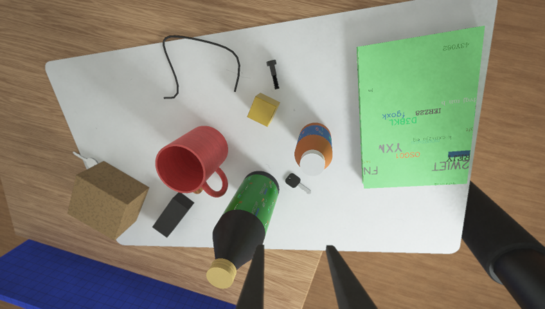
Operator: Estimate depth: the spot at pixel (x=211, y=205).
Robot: 19.6 inches
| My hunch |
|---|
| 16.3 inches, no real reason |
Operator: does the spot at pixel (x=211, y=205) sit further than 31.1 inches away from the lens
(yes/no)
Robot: no
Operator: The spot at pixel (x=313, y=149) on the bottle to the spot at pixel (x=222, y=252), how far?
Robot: 6.4 inches
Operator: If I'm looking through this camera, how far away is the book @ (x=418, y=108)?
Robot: 13.8 inches
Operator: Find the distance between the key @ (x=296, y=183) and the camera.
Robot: 17.4 inches
